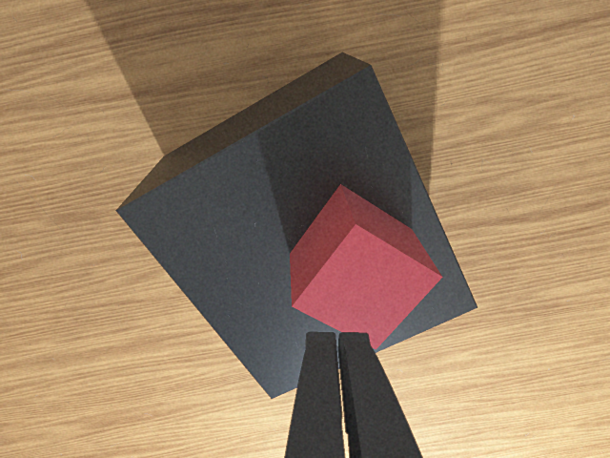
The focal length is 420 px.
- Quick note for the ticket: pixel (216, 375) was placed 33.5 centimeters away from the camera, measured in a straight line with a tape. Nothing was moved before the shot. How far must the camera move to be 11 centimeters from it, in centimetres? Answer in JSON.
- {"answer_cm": 22.5}
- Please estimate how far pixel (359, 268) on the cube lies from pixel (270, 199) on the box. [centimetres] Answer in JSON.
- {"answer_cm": 5.3}
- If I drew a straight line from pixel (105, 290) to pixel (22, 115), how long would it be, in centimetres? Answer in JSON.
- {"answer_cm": 12.2}
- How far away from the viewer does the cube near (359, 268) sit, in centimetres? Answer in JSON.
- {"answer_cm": 15.2}
